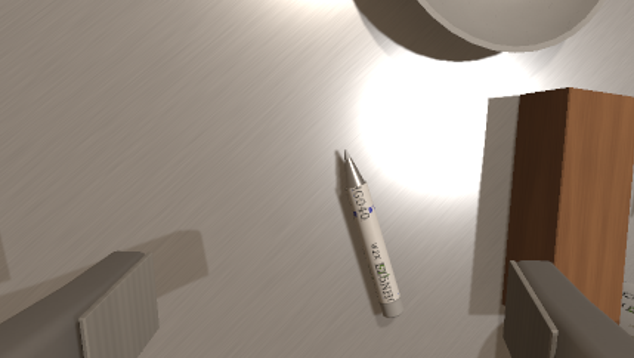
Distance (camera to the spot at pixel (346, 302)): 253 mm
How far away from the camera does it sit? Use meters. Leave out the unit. 0.253
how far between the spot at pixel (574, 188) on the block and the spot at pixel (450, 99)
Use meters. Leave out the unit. 0.075
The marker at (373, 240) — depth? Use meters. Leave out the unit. 0.242
